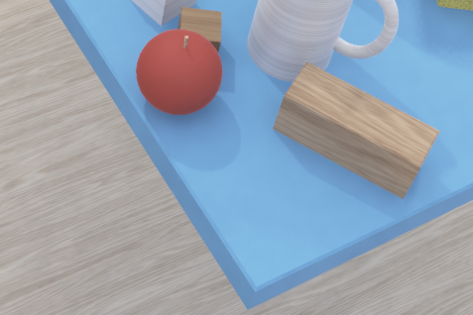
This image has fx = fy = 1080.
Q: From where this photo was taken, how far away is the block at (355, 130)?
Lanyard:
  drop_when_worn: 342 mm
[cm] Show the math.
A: Real size ≈ 10.3 cm
Edge pixels: (285, 92), (421, 164)
Apparent size = √((421 - 285)² + (164 - 92)²) = 154 px
Distance = focal length · real size / apparent size = 1080 · 10.3 / 154 = 72.2 cm
